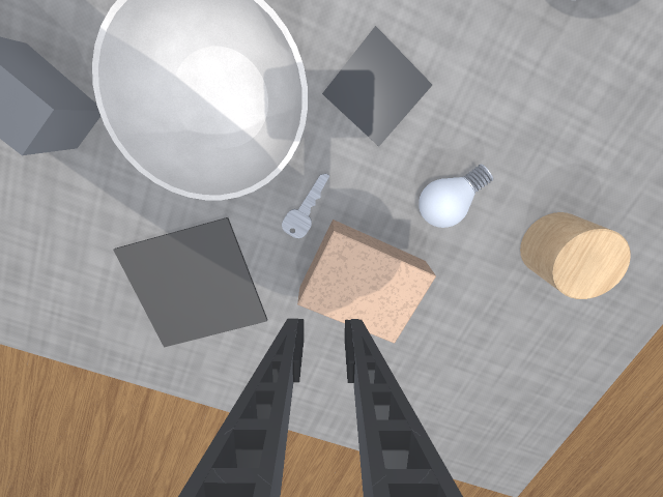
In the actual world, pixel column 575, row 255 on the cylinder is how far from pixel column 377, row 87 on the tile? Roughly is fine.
0.16 m.
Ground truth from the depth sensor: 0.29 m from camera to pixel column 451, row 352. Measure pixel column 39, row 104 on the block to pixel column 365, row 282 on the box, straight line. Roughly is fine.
0.2 m.
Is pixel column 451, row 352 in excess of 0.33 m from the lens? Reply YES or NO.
NO.
